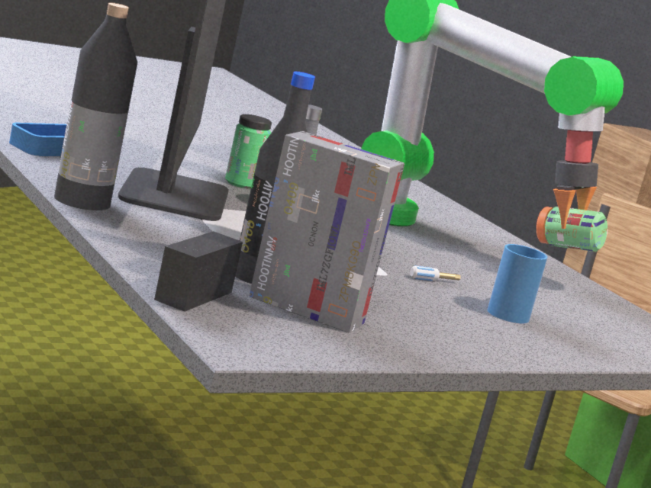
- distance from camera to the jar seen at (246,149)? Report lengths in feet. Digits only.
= 7.7
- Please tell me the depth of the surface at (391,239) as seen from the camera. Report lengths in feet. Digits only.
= 7.4
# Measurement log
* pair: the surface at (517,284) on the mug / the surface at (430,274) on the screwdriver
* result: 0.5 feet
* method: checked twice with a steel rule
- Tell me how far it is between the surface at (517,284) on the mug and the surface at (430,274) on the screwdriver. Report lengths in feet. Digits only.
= 0.5
